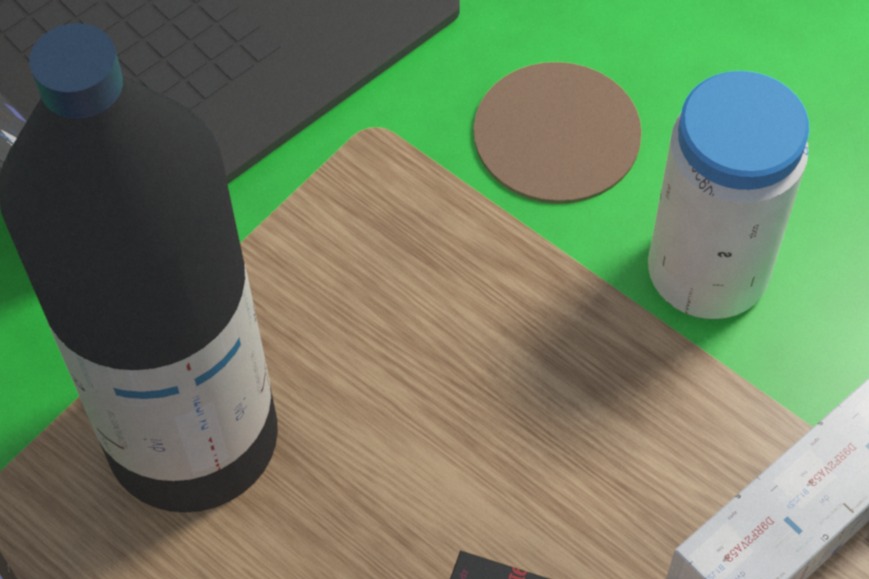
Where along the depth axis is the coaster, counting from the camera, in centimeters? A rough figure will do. 97 cm.
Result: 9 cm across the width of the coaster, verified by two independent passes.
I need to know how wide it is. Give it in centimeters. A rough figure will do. 9 cm.
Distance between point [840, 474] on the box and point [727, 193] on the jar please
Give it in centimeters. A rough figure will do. 14 cm.
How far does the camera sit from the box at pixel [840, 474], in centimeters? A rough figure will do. 81 cm.
